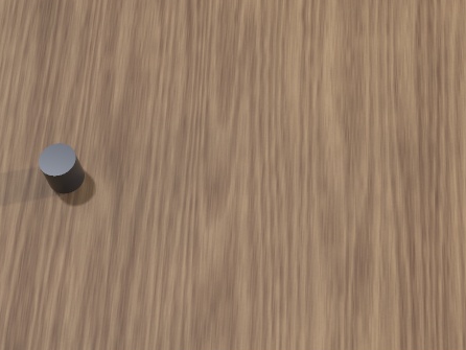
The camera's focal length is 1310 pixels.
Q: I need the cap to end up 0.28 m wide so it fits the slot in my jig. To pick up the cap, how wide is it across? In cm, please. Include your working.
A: Depth ≈ 50.9 cm
Opposite edges: (44, 177), (78, 160)
Span in the image = √((78 − 44)² + (177 − 160)²) = 38 px
Physical span = depth × span in the image / focal length = 50.9 × 38 / 1310 = 1.5 cm
